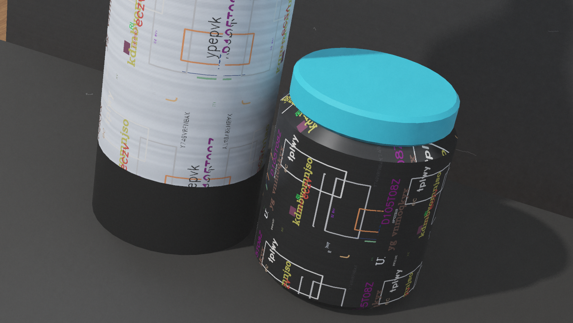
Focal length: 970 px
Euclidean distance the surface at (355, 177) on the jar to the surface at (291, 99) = 5 centimeters
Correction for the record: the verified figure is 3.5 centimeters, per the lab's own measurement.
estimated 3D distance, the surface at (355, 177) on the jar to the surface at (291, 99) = 3.5 centimeters
